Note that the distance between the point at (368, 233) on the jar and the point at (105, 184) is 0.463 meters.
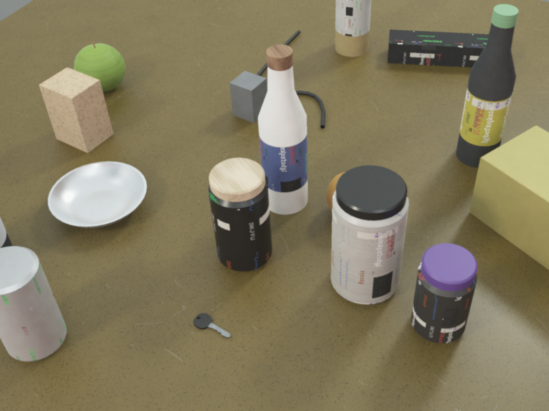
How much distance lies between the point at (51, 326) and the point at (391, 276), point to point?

0.411 meters

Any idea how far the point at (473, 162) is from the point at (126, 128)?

0.575 meters

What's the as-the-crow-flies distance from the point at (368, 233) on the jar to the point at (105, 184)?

0.463 meters

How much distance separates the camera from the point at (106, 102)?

1.235 meters

